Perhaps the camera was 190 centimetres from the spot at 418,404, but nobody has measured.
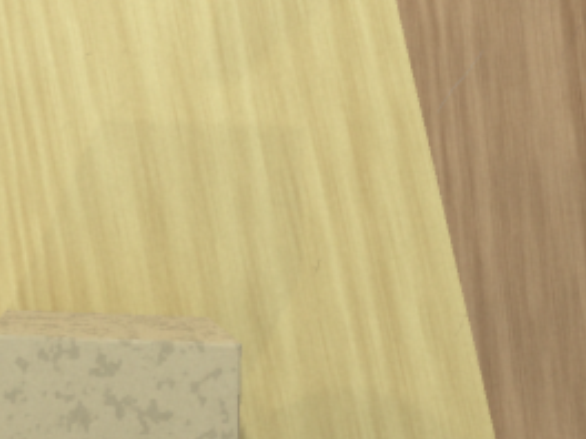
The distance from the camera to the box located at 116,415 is 16 centimetres.
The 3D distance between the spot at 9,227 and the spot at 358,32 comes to 13 centimetres.
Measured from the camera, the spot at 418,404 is 24 centimetres away.
